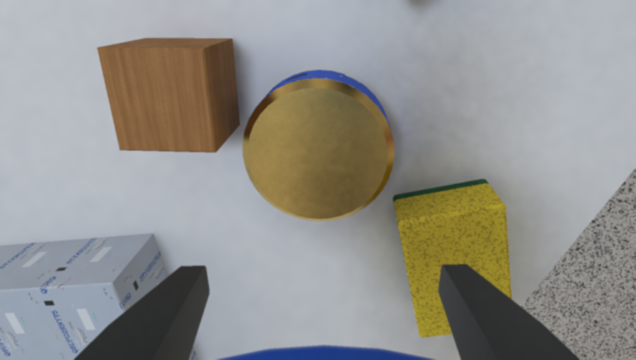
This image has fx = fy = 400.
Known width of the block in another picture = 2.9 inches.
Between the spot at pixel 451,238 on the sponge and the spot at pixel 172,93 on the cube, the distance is 6.7 inches.
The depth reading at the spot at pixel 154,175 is 10.7 inches.
